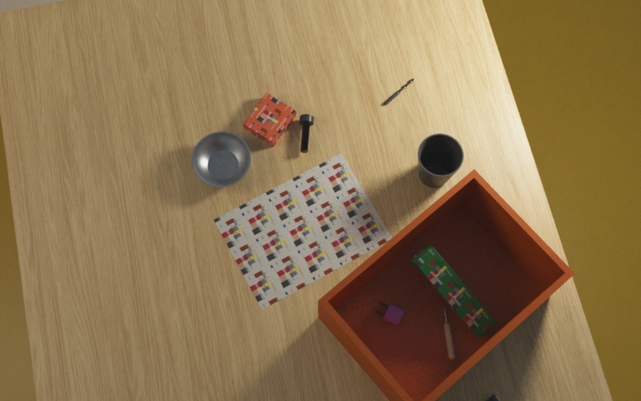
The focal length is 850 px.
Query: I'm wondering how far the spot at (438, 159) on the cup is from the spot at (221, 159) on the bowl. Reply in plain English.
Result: The straight-line distance between the spot at (221, 159) on the bowl and the spot at (438, 159) on the cup is 45 centimetres.
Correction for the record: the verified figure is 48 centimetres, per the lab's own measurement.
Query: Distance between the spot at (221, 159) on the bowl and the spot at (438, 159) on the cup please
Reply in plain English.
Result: Measured in 3D, the distance from the spot at (221, 159) on the bowl to the spot at (438, 159) on the cup is 48 centimetres.
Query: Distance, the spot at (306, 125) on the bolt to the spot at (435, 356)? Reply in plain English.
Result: The spot at (306, 125) on the bolt and the spot at (435, 356) are 57 centimetres apart.
